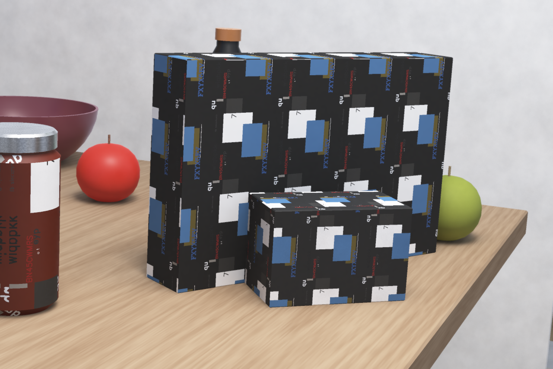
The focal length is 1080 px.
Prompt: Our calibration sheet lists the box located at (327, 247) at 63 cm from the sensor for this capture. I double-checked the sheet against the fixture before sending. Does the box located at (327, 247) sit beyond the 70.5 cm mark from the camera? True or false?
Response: false

